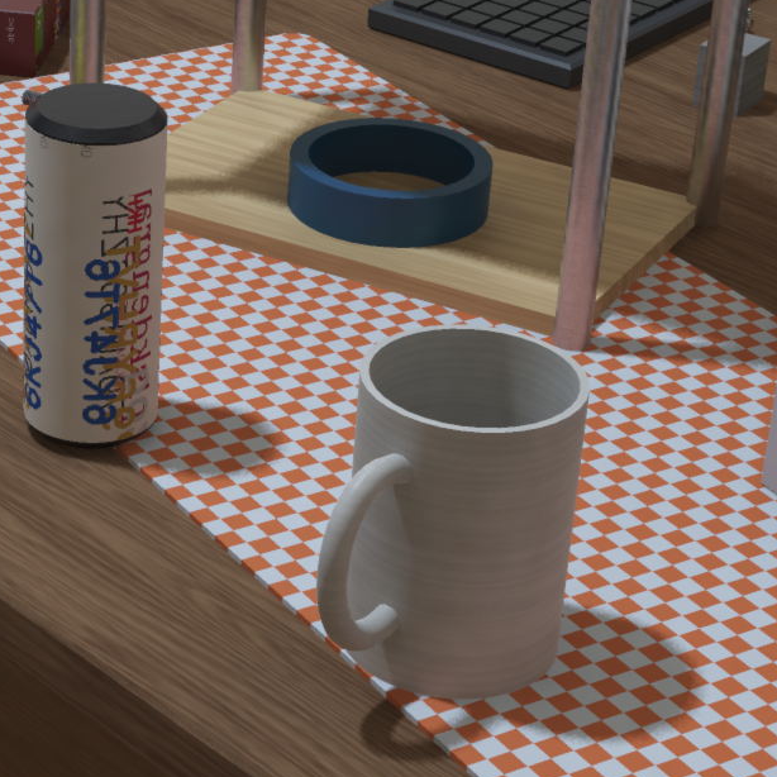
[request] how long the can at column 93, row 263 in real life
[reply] 14 cm
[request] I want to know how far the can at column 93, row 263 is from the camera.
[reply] 98 cm
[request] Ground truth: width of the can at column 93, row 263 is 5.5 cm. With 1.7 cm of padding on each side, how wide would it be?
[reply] 8.9 cm
